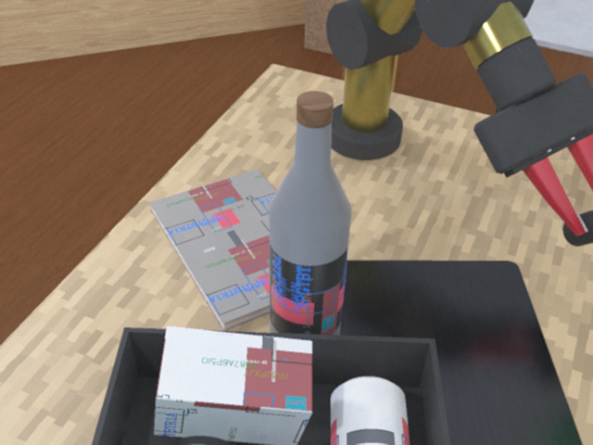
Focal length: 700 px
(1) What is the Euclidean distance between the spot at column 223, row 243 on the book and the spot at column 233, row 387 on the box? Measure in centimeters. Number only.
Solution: 30.9
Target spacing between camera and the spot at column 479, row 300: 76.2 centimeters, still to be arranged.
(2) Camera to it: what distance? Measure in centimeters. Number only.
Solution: 80.9
